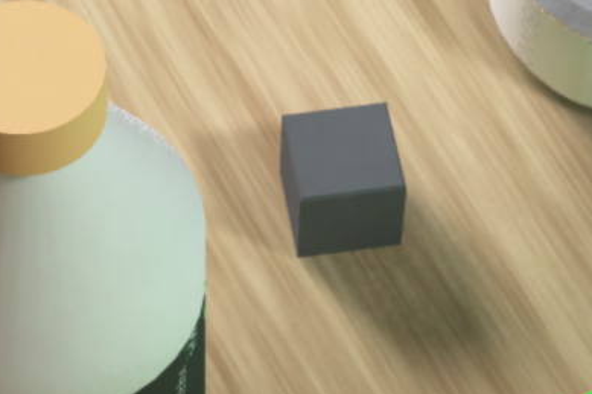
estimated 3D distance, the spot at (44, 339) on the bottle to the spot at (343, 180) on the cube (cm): 16
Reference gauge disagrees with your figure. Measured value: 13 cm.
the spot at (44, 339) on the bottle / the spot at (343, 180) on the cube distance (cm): 13
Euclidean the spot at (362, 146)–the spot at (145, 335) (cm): 13
